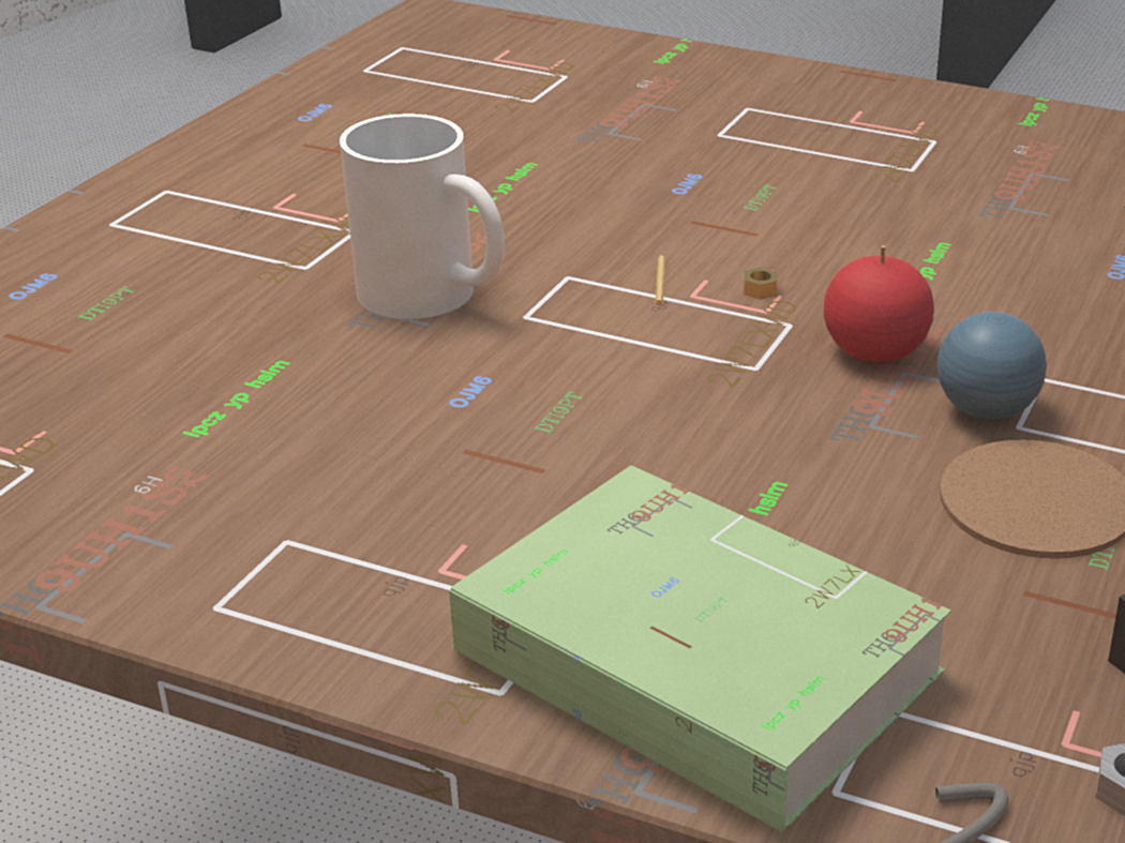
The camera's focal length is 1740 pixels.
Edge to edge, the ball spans 5.5 cm.
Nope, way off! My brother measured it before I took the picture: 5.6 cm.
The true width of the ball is 5.6 cm.
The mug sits 97.7 cm from the camera.
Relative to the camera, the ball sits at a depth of 89.6 cm.
